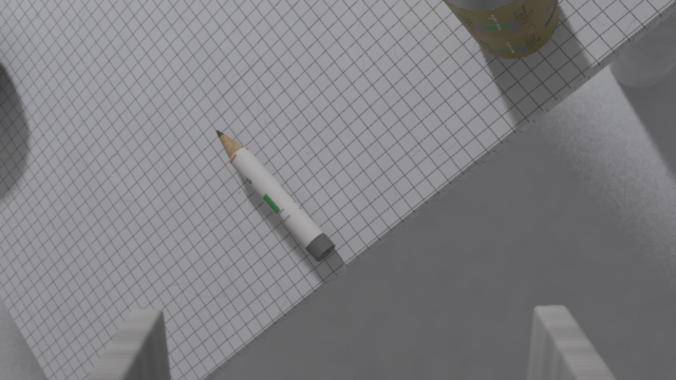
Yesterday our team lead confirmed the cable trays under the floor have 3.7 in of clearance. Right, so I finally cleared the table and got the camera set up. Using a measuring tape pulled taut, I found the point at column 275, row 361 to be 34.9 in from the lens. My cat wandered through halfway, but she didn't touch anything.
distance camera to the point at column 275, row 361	34.9 in
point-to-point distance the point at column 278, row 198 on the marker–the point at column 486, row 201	19.6 in
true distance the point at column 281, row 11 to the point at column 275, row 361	25.9 in
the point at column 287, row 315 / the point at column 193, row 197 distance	3.4 in
